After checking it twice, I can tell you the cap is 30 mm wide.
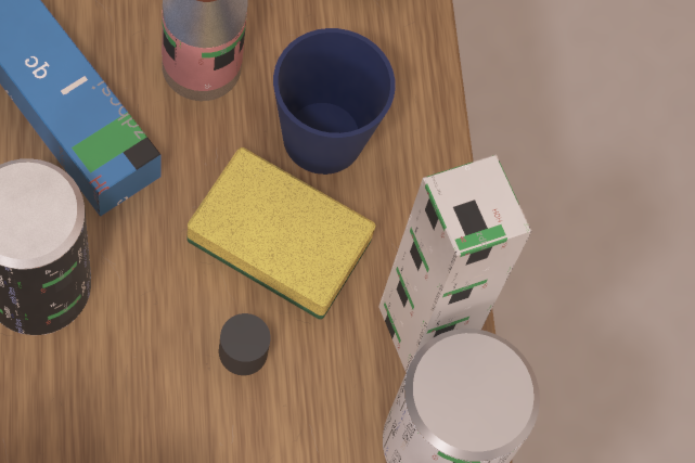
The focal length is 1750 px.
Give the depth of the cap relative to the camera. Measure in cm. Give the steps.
Physical span ≈ 3.0 cm (from the question)
Edges: (219, 344), (269, 344)
Apparent span = 269 - 219 = 50 px
Depth = focal length * physical span / apparent span = 1750 * 3.0 / 50 = 105.0 cm
